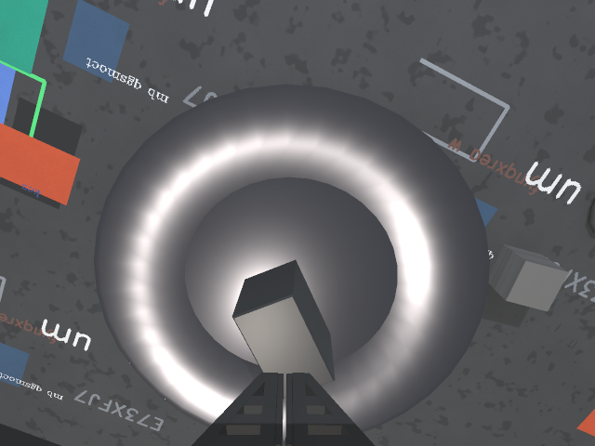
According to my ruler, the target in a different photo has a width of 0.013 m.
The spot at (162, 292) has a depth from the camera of 0.228 m.
